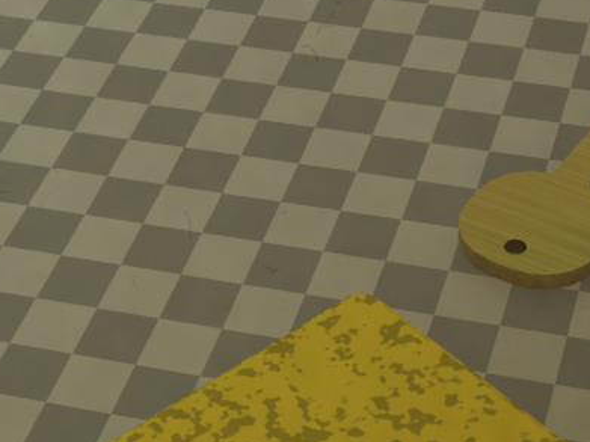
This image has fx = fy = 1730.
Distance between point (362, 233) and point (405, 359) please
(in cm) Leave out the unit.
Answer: 7.2
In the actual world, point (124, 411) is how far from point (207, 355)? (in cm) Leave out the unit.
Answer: 1.8
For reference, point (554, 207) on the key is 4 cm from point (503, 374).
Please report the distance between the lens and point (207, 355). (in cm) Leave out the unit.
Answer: 29.3
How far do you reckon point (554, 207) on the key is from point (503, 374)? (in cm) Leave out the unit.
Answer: 4
